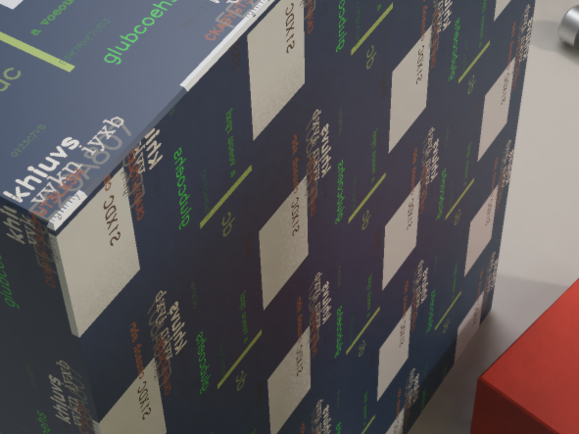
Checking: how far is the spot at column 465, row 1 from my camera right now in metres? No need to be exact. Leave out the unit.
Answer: 0.4
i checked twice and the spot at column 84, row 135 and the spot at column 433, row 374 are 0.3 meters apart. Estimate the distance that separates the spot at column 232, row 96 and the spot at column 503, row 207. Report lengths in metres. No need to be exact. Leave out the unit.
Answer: 0.25
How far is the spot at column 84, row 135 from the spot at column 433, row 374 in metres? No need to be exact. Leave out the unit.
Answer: 0.3
